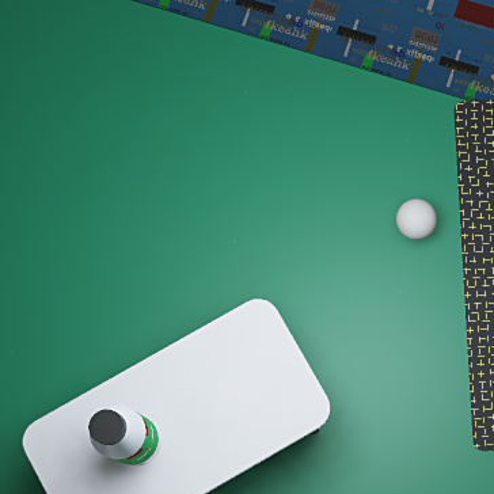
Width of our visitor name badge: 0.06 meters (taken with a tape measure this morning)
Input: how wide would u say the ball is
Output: Close to 0.04 meters.
